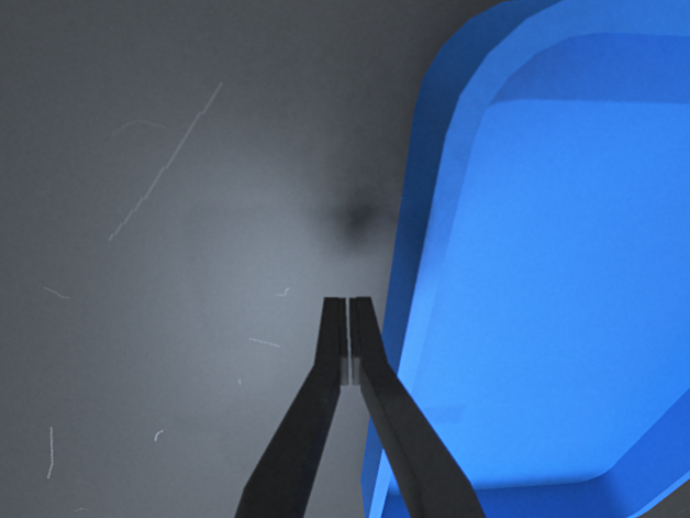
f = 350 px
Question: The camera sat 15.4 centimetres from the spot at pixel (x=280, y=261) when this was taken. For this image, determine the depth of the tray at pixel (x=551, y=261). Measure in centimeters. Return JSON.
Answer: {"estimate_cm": 16.2}

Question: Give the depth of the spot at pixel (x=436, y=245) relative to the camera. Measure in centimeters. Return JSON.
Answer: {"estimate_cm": 11.4}

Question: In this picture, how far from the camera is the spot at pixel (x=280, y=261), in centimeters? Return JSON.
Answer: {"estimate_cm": 15.4}

